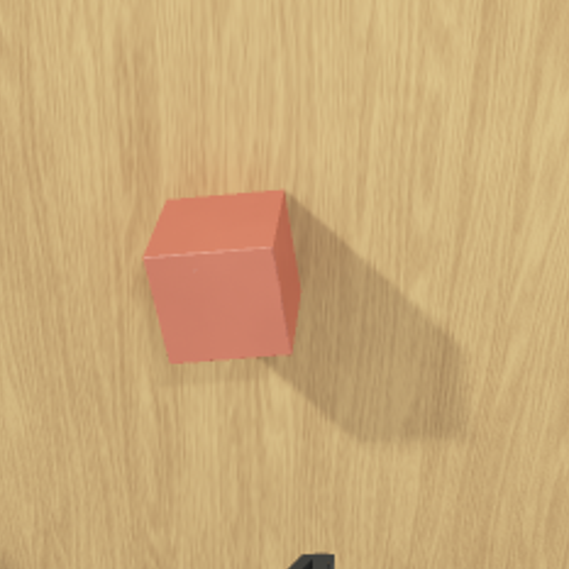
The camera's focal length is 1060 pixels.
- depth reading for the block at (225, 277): 41.8 centimeters
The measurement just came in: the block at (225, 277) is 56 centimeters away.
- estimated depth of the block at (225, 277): 56 centimeters
